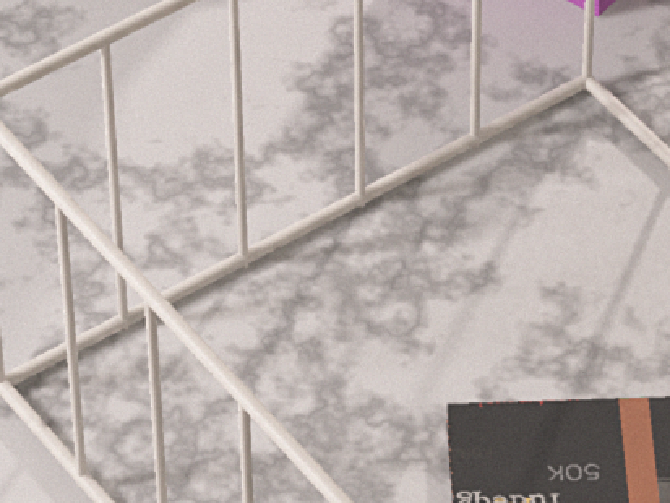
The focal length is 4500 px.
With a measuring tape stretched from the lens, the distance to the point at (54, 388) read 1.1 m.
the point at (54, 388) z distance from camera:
1.1 m
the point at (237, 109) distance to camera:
1.09 m
